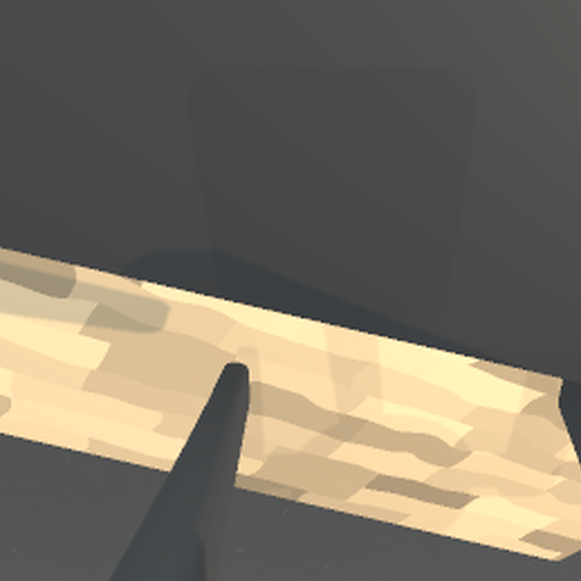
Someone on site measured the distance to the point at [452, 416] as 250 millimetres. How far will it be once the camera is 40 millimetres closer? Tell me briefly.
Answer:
Going by the figure you gave, it's 210 millimetres.
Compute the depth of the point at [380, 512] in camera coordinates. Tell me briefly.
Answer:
That's 307 millimetres.
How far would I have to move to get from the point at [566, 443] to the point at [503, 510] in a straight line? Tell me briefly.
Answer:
It comes to 58 millimetres.
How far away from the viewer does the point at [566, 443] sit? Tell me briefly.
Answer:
The depth is 263 millimetres.
